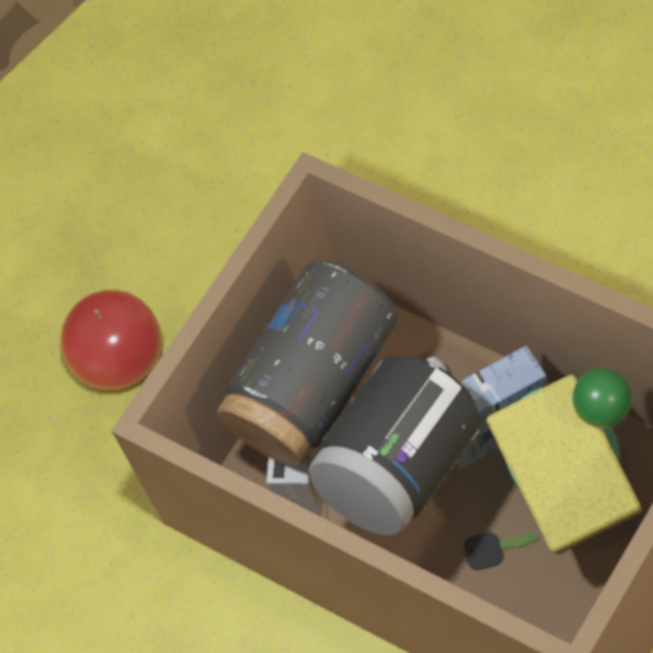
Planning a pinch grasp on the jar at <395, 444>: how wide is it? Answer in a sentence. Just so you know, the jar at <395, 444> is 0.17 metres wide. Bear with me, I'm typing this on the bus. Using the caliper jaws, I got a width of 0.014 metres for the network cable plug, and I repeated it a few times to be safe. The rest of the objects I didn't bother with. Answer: The stated value is 0.17 metres.
